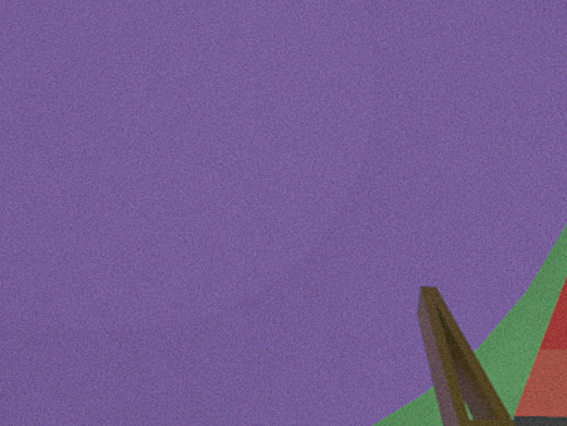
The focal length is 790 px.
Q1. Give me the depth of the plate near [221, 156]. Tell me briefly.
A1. The plate near [221, 156] sits 211 millimeters from the camera.

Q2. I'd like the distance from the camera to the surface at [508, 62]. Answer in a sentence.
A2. The camera sees the surface at [508, 62] at a depth of 191 millimeters.

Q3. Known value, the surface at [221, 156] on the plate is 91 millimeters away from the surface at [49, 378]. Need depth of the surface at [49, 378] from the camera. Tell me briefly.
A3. The surface at [49, 378] sits 242 millimeters from the camera.

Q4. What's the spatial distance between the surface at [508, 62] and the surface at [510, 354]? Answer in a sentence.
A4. Going straight from the surface at [508, 62] to the surface at [510, 354] covers 102 millimeters.

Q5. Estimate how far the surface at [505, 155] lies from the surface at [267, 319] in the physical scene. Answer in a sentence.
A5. The surface at [267, 319] and the surface at [505, 155] are 83 millimeters apart.

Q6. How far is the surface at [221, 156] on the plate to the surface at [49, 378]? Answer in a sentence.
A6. Measured in 3D, the distance from the surface at [221, 156] on the plate to the surface at [49, 378] is 91 millimeters.

